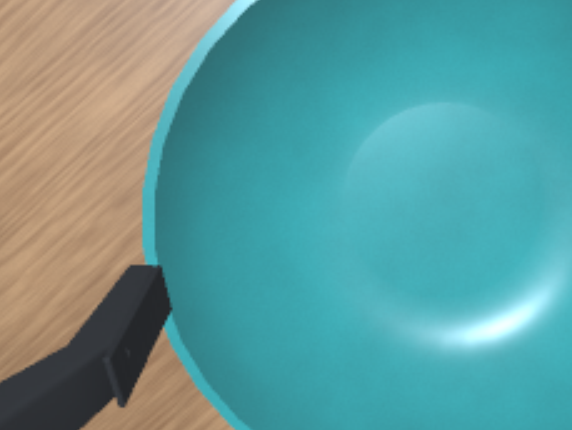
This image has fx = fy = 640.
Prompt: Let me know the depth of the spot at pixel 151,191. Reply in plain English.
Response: The depth of the spot at pixel 151,191 is 6.7 in.

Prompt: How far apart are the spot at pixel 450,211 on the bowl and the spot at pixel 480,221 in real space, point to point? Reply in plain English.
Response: As the crow flies, the spot at pixel 450,211 on the bowl to the spot at pixel 480,221 is 0.4 in.

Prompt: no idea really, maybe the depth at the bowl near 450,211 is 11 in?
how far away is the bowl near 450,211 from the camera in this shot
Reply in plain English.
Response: The depth of the bowl near 450,211 is 7.7 in.

